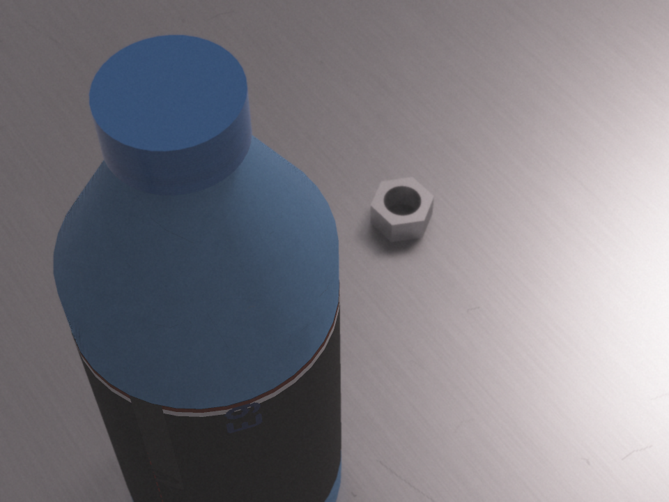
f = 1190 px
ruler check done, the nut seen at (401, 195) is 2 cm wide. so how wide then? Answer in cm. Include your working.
Physical span ≈ 2.0 cm (given)
So the width is 2.0 cm.
